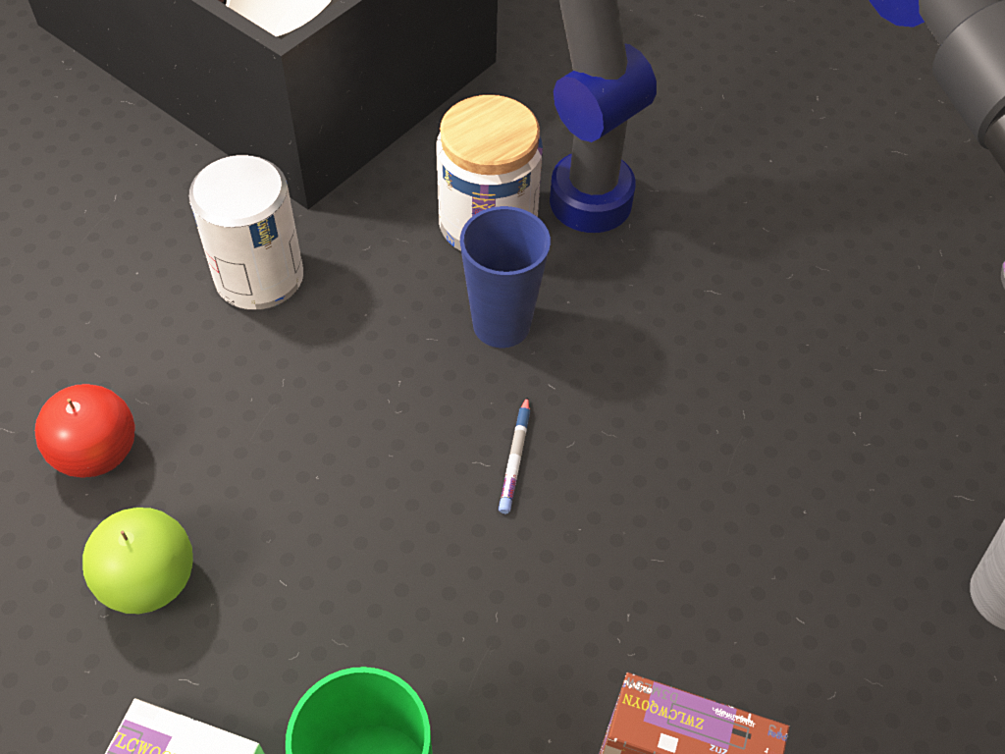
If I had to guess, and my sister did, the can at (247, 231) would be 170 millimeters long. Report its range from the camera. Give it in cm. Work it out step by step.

True size ~ 12.3 cm
Edges: (229, 157), (267, 307)
Apparent size = sqrt((267 - 229)**2 + (307 - 157)**2) = 155 px
Focal length ~ 1110 px
Depth = focal length * true size / apparent size = 1110 * 12.3 / 155 = 88.1 cm
